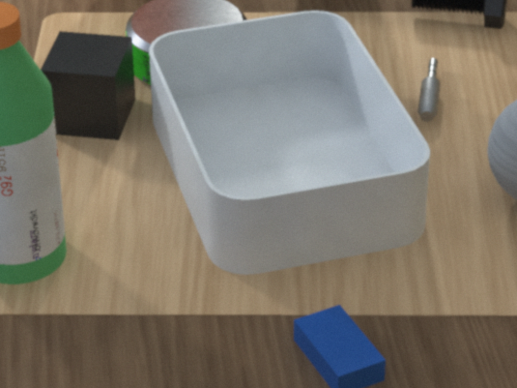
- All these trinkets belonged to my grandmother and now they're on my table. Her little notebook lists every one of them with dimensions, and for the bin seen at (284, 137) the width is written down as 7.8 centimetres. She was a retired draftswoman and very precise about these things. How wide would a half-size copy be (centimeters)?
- 3.9 centimetres
